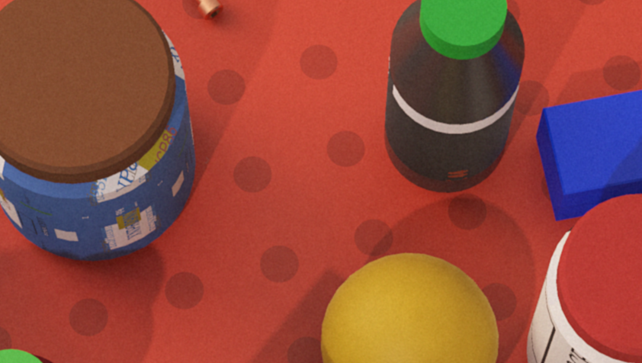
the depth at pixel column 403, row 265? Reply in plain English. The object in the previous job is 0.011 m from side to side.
I'd estimate 0.908 m.
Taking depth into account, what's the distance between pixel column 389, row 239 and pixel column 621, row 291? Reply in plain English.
roughly 0.147 m
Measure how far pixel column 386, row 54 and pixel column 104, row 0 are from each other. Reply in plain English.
~0.149 m
